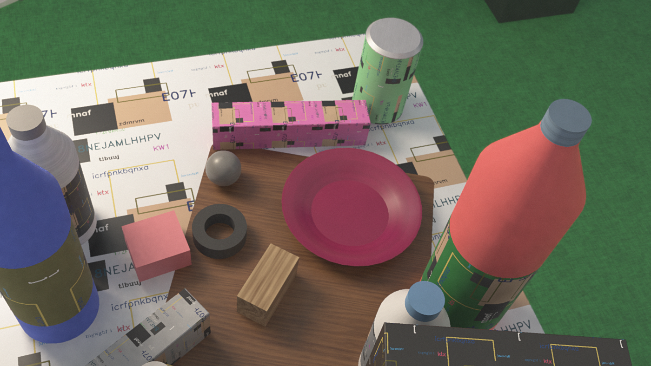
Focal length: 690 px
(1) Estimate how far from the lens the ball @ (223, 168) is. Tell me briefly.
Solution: The ball @ (223, 168) is at a depth of 756 millimetres.
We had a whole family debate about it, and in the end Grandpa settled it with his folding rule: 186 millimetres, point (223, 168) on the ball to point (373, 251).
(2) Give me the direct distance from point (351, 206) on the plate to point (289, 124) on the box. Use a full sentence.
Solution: Measured in 3D, the distance from point (351, 206) on the plate to point (289, 124) on the box is 118 millimetres.
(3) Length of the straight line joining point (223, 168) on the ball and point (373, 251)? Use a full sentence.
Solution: The 3D distance between point (223, 168) on the ball and point (373, 251) comes to 186 millimetres.
